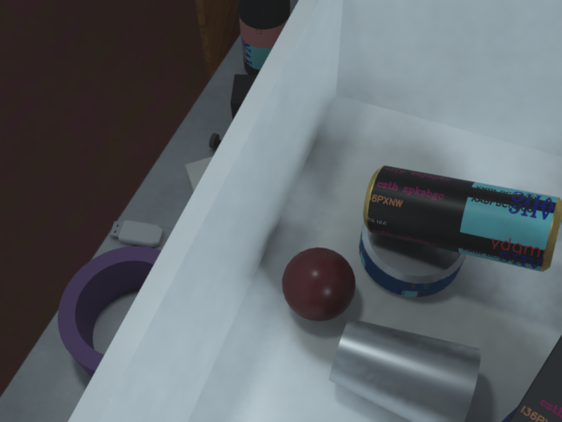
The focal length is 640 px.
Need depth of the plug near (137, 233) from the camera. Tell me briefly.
Looks like 548 millimetres.
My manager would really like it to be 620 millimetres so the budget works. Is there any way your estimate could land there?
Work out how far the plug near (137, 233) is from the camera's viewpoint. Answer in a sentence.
I'd estimate 548 millimetres.
